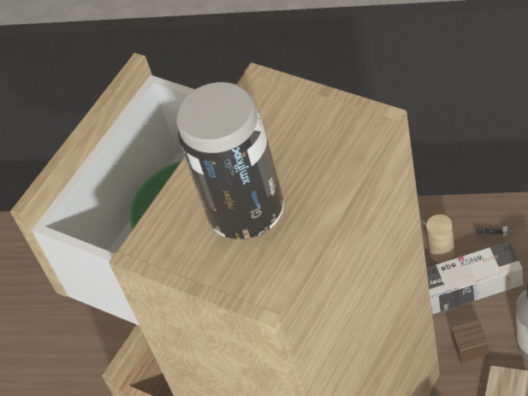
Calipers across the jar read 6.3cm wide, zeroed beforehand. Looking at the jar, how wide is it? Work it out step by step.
Actual size ~ 6.3 cm (given)
There's nothing to calculate: the width is 6.3 cm.
